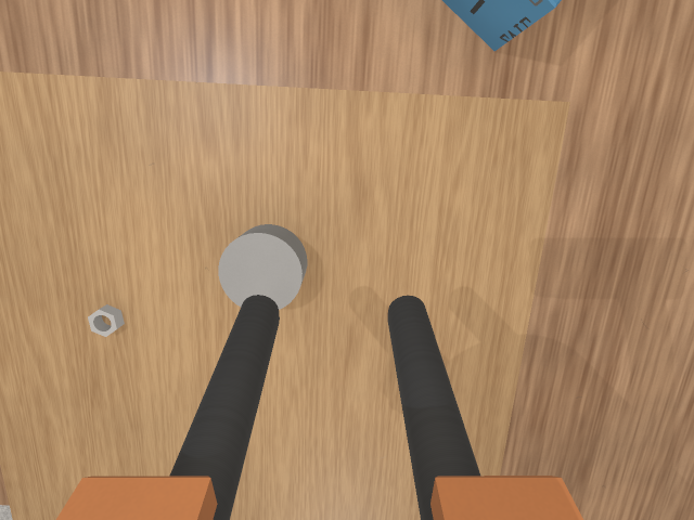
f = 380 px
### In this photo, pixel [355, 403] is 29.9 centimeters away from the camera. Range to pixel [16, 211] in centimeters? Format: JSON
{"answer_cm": 26}

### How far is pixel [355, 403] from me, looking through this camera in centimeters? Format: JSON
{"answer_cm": 29.9}

